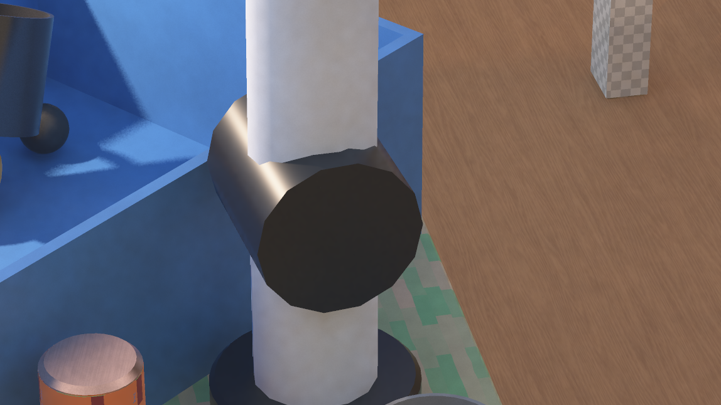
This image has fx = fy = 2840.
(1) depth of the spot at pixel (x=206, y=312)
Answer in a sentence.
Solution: Relative to the camera, the spot at pixel (x=206, y=312) sits at a depth of 1.95 meters.
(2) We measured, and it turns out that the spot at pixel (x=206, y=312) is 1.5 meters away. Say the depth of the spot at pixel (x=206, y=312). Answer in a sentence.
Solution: The z-distance from the camera to the spot at pixel (x=206, y=312) is 1.5 meters.
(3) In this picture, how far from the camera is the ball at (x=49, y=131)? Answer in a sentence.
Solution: The ball at (x=49, y=131) sits 1.7 meters from the camera.
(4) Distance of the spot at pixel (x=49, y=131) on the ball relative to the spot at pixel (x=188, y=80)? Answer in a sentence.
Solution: From the spot at pixel (x=49, y=131) on the ball to the spot at pixel (x=188, y=80) it is 0.09 meters.
